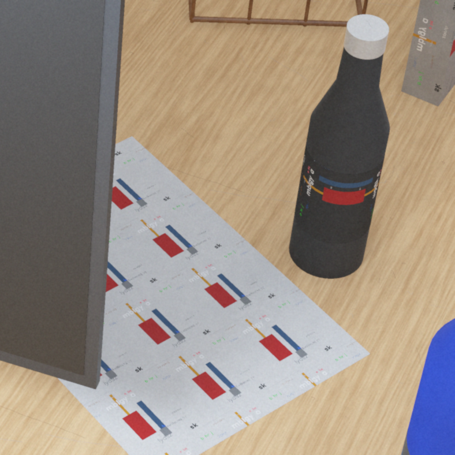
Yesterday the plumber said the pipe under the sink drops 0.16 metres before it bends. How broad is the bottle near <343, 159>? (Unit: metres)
Approximately 0.06 metres
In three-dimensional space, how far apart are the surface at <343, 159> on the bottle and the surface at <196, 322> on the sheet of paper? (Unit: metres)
Approximately 0.17 metres
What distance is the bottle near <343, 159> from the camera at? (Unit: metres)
Approximately 1.38 metres
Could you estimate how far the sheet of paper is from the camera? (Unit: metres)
Approximately 1.44 metres
